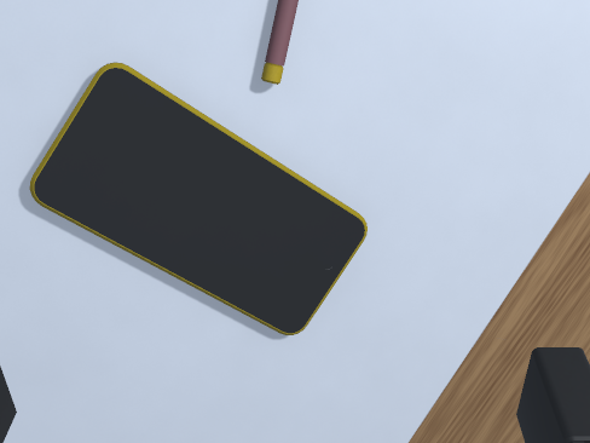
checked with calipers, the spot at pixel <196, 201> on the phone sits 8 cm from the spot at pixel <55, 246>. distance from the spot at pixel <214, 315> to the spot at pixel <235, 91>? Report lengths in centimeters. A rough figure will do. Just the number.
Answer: 13
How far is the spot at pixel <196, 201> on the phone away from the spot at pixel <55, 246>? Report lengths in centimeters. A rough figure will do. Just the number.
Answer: 8
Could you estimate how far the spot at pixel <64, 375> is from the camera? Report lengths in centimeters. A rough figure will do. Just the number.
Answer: 39
